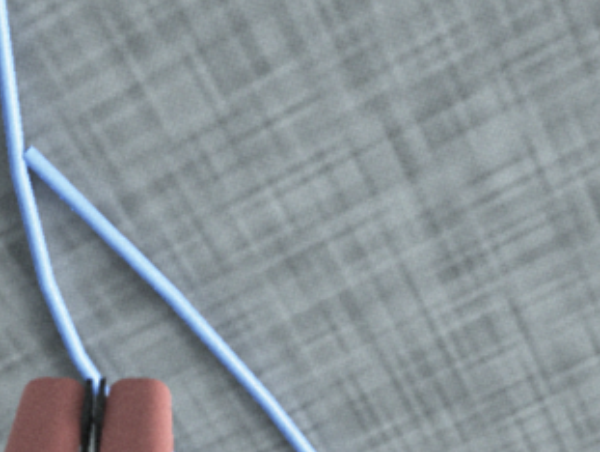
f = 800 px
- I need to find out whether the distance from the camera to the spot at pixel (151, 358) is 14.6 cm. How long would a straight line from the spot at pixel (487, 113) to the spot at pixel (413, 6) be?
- Straight line: 4.8 cm.
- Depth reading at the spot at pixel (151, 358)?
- Depth: 31.2 cm.
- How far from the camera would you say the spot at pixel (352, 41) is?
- Maybe 28.5 cm.
